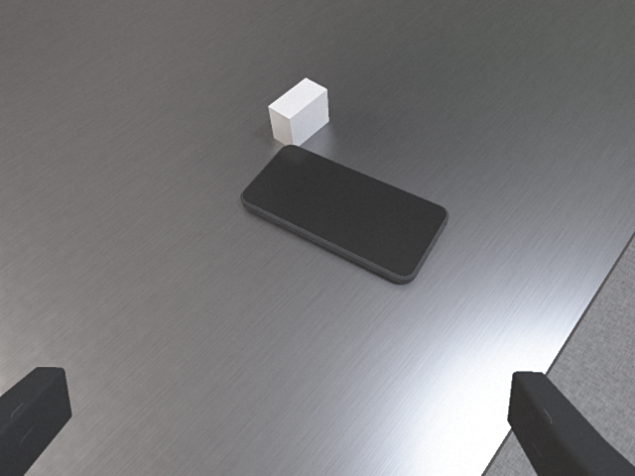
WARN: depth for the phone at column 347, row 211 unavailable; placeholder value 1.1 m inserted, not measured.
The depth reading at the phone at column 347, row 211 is 0.348 m.
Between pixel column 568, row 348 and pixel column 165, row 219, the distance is 1.109 m.
